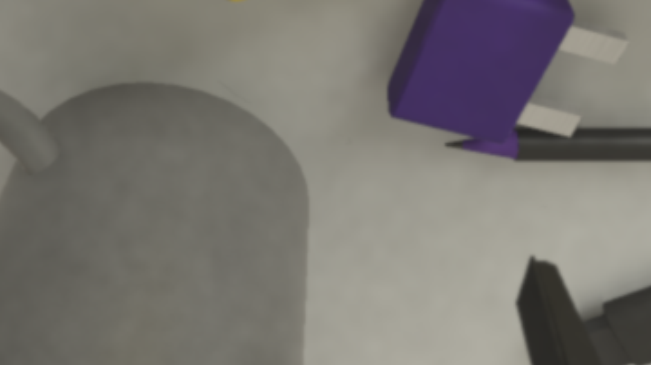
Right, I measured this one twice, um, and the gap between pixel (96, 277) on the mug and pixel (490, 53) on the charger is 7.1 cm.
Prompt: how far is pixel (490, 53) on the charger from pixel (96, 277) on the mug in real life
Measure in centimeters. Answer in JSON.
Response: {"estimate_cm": 7.1}

